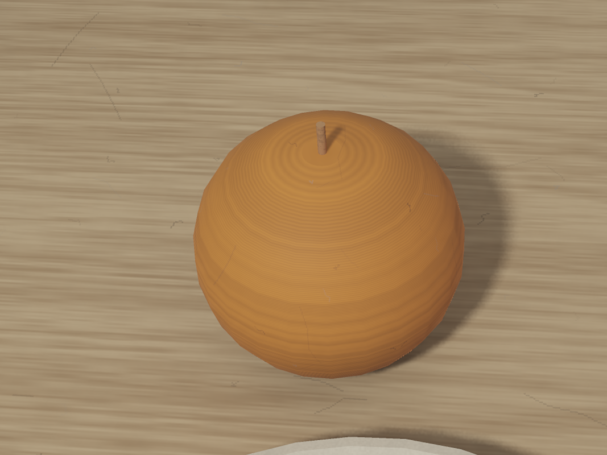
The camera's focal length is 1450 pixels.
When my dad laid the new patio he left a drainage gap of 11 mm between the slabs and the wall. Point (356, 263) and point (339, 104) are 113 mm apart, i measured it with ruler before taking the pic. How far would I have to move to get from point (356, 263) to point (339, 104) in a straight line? 113 mm
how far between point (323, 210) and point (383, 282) 19 mm
